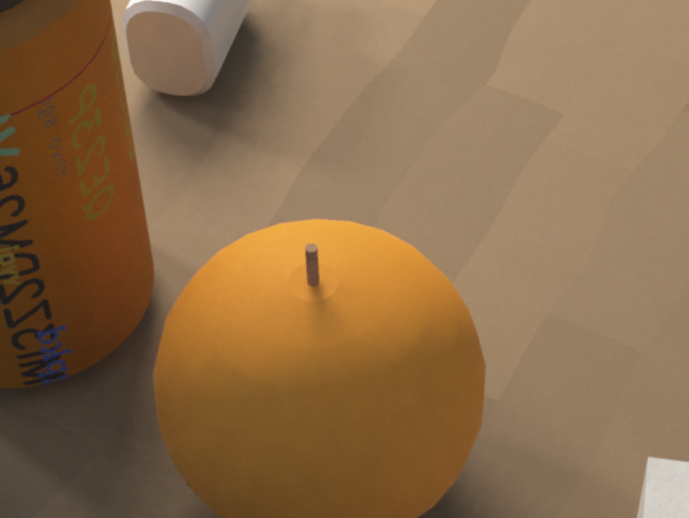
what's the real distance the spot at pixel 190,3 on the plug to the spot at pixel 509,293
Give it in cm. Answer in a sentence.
The distance is about 11.7 centimetres.

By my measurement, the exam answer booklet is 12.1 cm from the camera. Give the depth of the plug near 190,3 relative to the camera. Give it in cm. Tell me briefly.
Roughly 45.7 centimetres from the viewpoint.

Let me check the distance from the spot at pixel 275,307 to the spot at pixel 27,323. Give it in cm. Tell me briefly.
Somewhere around 7.6 centimetres.

